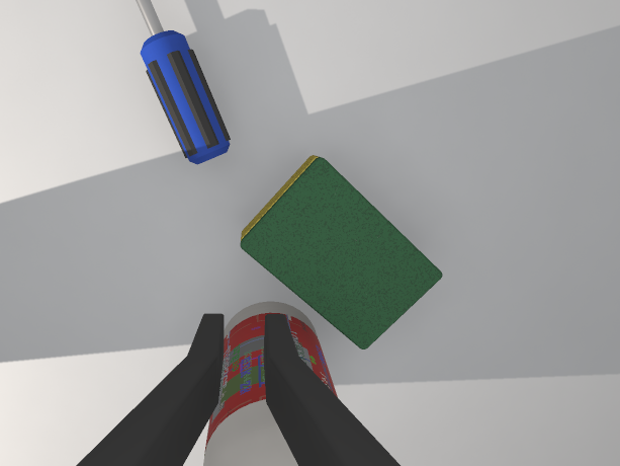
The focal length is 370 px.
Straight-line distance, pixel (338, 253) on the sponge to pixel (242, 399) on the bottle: 8 cm.
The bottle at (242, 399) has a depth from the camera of 14 cm.
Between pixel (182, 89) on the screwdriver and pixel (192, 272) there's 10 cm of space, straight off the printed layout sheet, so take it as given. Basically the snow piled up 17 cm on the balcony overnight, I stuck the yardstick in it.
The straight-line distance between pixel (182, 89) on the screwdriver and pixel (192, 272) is 10 cm.
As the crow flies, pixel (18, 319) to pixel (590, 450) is 40 cm.
